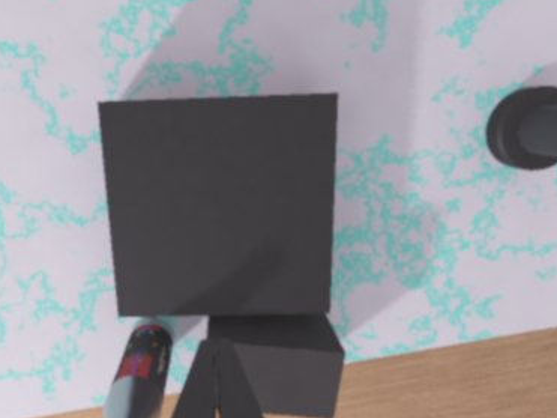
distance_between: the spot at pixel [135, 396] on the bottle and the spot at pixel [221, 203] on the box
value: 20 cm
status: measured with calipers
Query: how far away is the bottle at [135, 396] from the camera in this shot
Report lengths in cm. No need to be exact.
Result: The camera is 34 cm from the bottle at [135, 396].
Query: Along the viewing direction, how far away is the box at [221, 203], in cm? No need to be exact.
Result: 35 cm.
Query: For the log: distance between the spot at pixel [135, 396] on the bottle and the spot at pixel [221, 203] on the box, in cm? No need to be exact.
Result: You said it's 20 cm.
